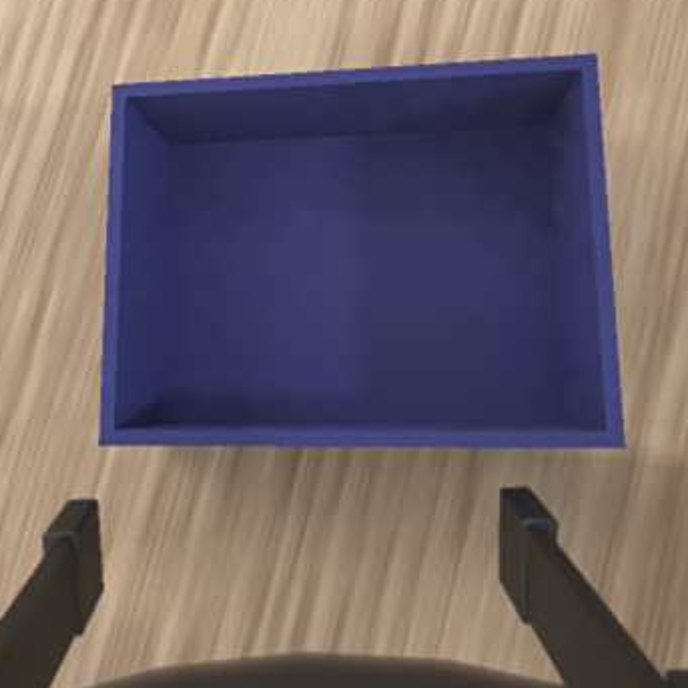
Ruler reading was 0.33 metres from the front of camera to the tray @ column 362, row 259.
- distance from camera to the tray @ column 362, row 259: 0.33 metres.
